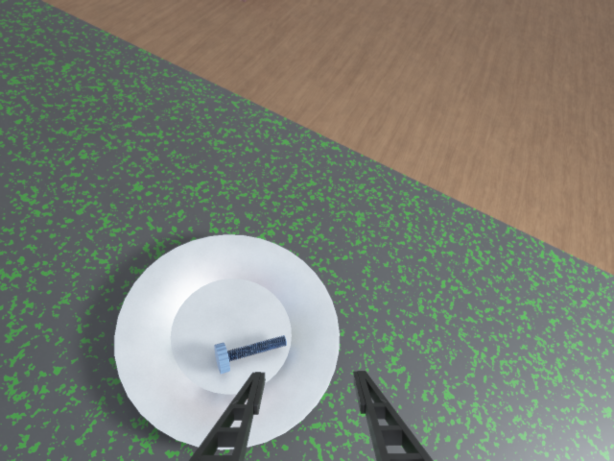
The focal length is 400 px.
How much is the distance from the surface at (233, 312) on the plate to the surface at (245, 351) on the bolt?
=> 3.6 cm
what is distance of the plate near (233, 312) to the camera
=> 29.6 cm
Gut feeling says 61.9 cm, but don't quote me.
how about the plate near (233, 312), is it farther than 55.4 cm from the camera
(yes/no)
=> no
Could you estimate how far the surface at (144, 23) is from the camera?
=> 169.5 cm
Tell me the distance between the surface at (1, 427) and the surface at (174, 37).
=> 175.7 cm
